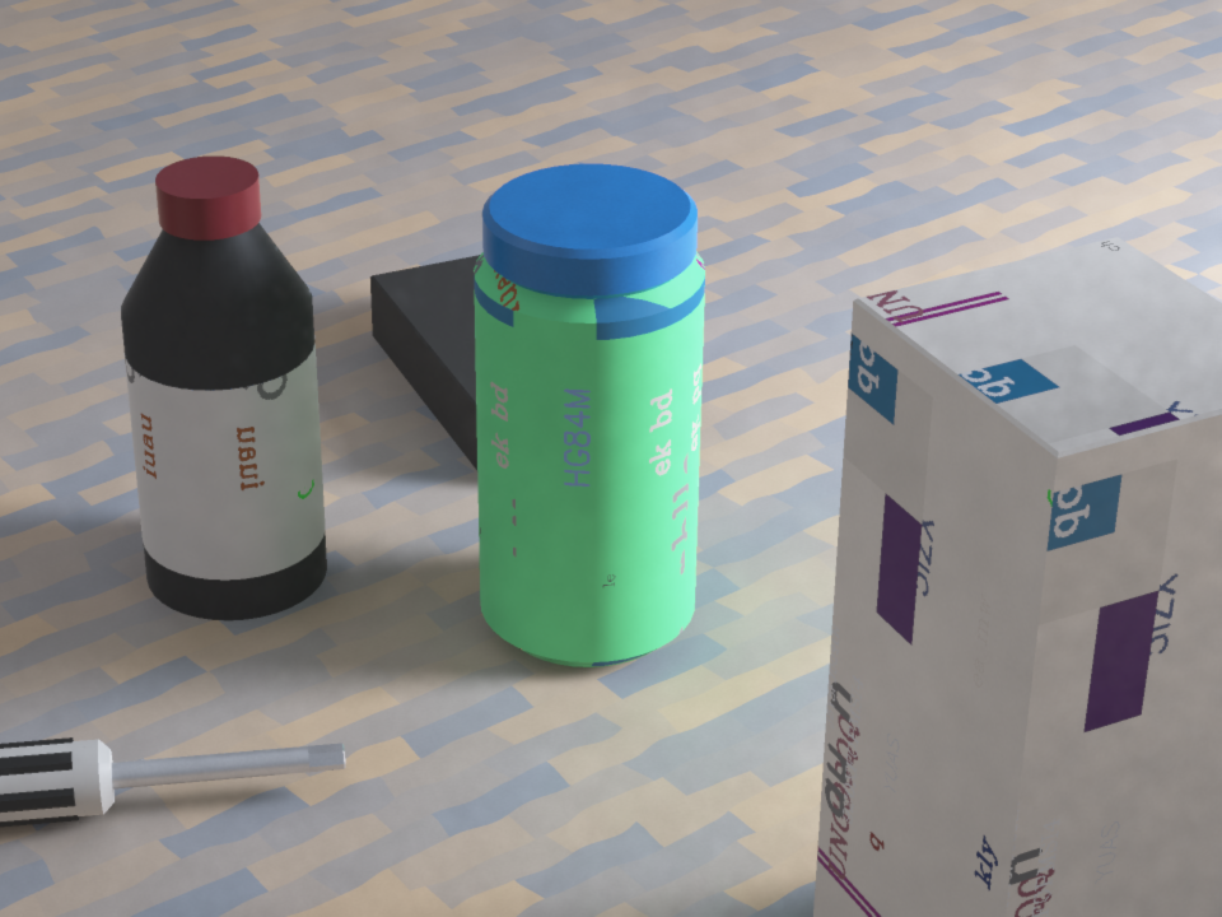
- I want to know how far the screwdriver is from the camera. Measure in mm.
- 693 mm.
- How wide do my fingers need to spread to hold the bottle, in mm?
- 55 mm.
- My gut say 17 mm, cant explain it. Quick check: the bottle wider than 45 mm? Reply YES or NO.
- YES.
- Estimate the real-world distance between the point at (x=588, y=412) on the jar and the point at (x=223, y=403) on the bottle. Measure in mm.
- 111 mm.
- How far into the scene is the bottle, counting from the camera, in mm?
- 749 mm.
